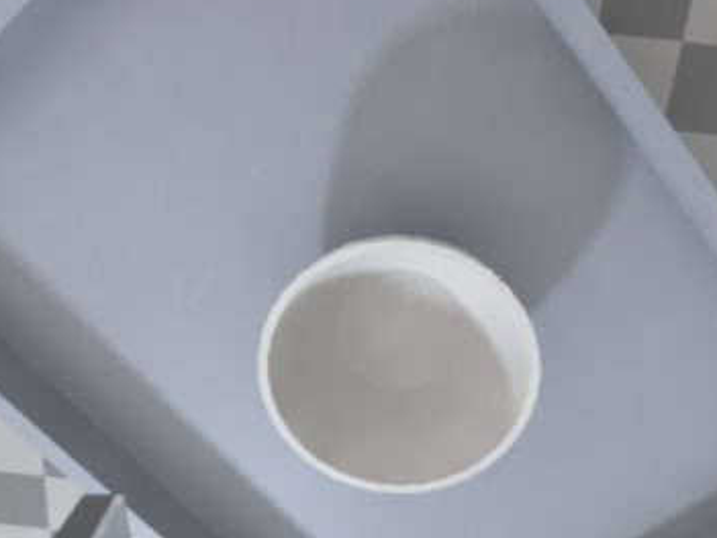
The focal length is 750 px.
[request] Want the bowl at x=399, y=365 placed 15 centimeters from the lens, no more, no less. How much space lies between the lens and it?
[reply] 27 centimeters
